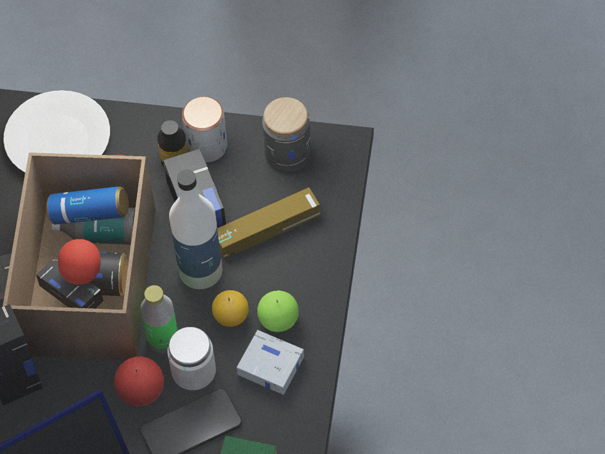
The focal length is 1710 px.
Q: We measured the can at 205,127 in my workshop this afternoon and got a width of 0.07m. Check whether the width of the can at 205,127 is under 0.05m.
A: no
